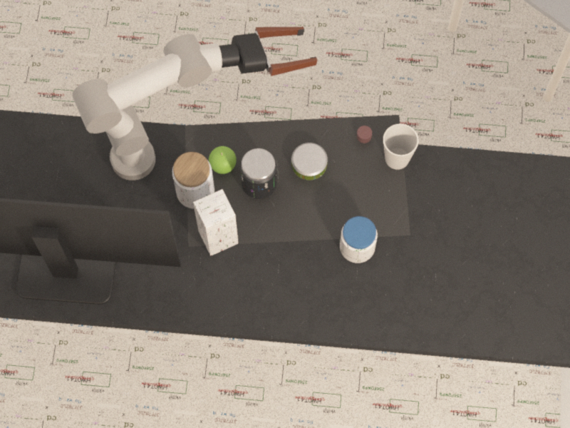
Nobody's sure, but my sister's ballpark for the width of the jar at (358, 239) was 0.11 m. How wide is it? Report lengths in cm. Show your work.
Depth ~ 290.6 cm
Endpoints: (340, 236), (375, 242)
Span in the image = sqrt((375 - 340)**2 + (242 - 236)**2) = 36 px
Focal length ~ 1290 px
Real span = depth * span in the image / focal length = 290.6 * 36 / 1290 = 8.1 cm
